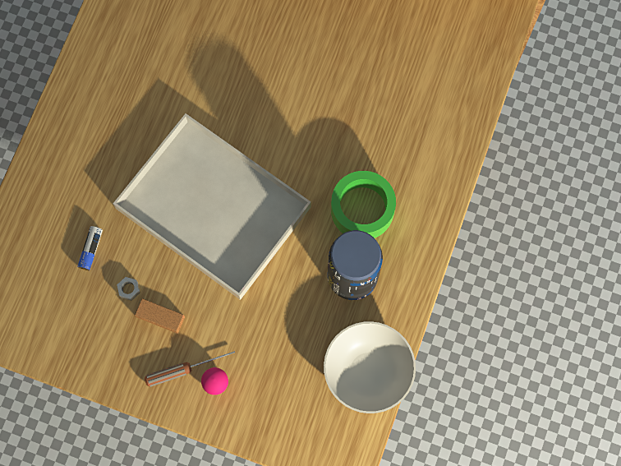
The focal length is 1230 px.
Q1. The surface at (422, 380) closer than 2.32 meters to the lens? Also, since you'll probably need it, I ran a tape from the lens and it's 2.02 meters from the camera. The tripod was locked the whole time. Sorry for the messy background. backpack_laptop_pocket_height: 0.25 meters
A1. Yes

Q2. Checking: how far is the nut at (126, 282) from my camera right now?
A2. 1.56 meters

